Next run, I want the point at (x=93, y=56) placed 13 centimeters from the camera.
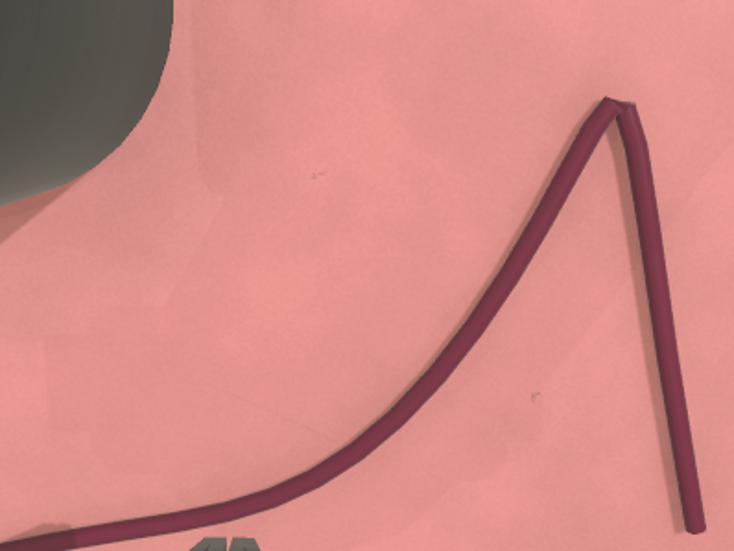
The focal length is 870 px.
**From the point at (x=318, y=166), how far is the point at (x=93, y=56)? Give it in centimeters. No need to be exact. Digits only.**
7

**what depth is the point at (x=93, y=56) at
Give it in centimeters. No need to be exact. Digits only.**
14

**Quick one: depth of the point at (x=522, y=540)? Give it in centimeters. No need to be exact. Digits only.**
22

